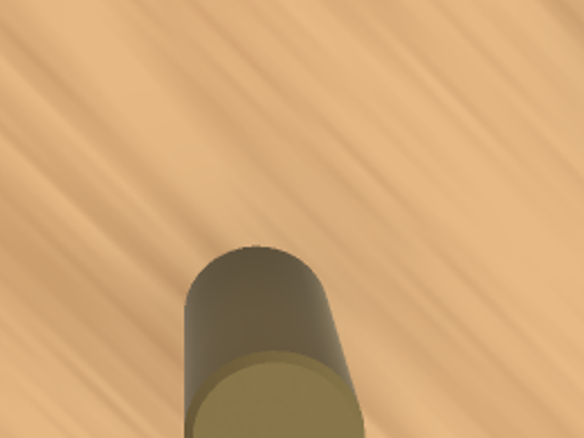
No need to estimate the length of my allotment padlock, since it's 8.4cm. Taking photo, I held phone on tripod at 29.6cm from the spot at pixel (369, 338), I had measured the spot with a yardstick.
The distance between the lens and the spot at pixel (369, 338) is 29.6cm.
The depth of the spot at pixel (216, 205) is 28.6cm.
